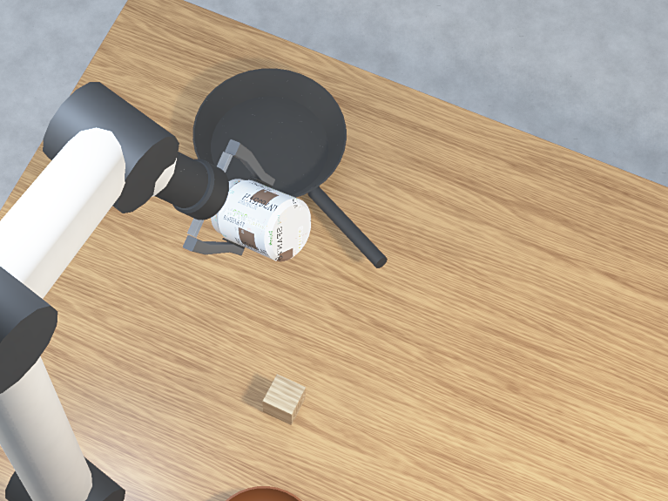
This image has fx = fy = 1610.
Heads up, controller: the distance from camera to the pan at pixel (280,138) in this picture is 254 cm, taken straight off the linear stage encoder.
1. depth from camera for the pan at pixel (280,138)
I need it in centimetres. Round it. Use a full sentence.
The range from the camera to the pan at pixel (280,138) is 254 cm.
